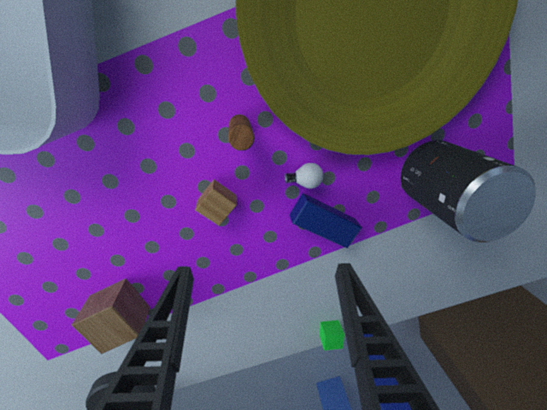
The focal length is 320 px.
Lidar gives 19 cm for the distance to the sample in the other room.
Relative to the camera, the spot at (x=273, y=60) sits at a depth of 29.9 cm.
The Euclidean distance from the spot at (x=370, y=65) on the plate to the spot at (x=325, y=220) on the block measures 16.7 cm.
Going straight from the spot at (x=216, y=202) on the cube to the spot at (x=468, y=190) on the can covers 23.2 cm.
